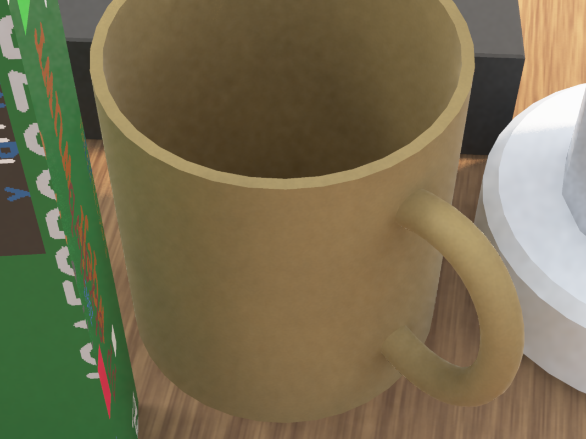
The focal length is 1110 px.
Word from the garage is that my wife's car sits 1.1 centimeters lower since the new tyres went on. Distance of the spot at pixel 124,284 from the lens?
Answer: 33.7 centimeters
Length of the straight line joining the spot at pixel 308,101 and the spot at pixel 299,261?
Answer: 9.2 centimeters
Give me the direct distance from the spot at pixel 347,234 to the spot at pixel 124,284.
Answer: 11 centimeters
